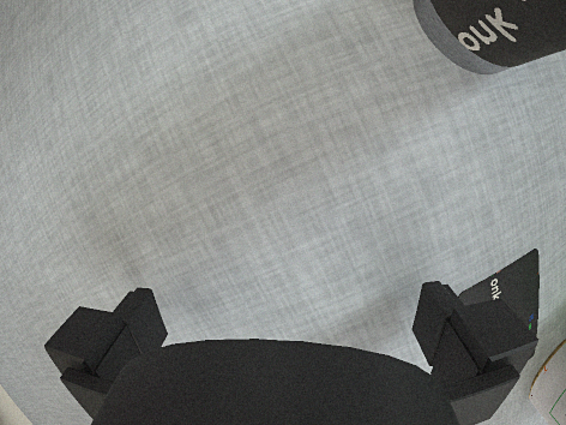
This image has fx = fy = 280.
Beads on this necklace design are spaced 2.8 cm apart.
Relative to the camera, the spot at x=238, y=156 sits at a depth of 10.2 cm.
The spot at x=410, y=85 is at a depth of 9.1 cm.
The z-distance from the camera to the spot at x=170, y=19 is 9.2 cm.
